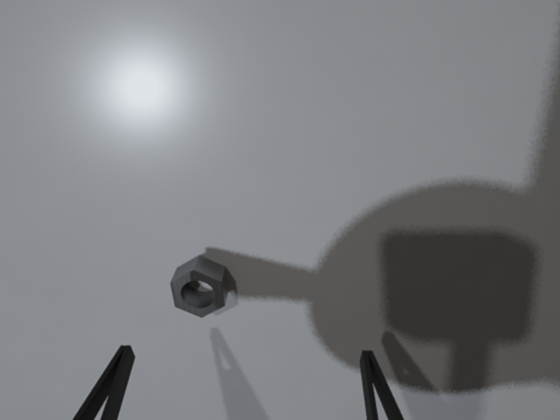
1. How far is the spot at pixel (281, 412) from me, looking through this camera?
200 mm.
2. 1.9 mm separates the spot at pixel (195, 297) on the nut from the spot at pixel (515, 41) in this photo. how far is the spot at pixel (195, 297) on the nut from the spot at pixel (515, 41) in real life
I think there's been a mix-up: it looks like 139 mm, not 1.9 mm.
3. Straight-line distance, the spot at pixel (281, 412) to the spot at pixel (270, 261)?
85 mm.
